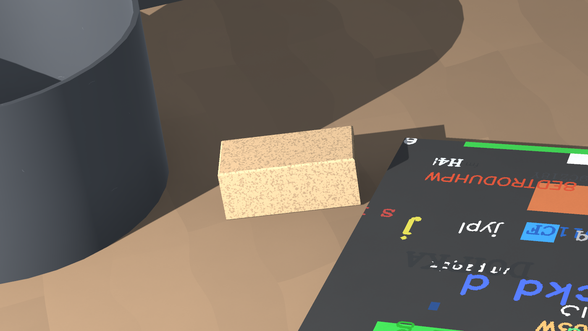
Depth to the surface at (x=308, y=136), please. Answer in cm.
74.9 centimetres.
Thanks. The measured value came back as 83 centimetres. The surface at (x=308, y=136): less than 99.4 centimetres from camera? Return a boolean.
True
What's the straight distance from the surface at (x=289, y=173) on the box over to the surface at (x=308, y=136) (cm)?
3.2 centimetres.
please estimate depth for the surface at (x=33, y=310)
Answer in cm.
77.7 centimetres.
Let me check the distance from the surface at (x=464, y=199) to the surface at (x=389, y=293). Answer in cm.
8.7 centimetres.
